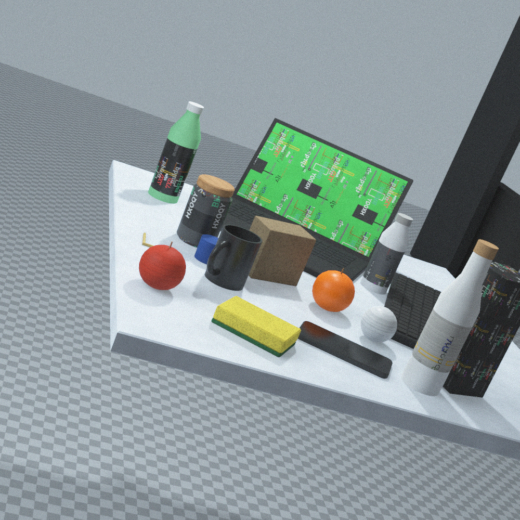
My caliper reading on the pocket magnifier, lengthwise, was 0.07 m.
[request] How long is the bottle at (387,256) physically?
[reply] ~0.15 m
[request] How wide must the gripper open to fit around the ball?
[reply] ~0.06 m
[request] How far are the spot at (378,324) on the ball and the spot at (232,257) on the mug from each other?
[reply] ~0.25 m
